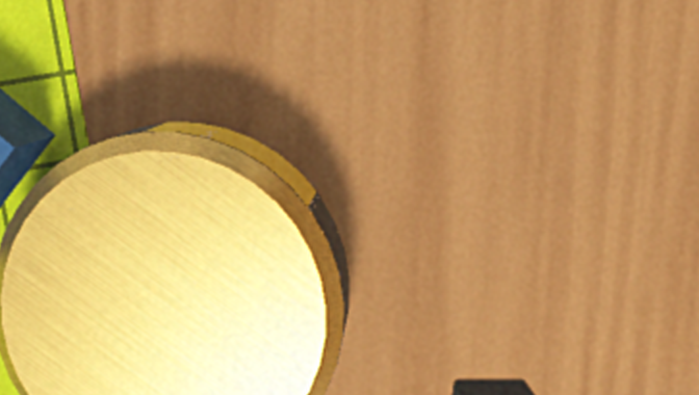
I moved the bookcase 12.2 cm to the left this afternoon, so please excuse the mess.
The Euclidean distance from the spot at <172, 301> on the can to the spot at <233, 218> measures 2.4 cm.
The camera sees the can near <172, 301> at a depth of 26.6 cm.
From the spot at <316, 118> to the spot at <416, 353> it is 6.5 cm.
